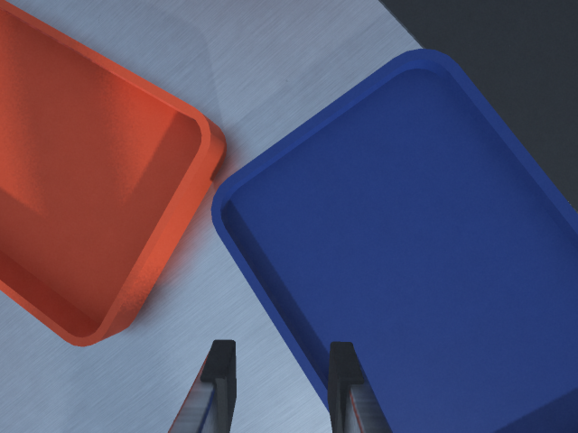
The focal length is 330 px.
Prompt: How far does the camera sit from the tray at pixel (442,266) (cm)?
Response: 16.3 cm.

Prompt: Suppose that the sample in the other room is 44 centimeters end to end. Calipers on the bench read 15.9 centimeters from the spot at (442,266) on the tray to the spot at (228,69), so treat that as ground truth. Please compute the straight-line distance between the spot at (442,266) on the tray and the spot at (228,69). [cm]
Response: 15.9 cm.

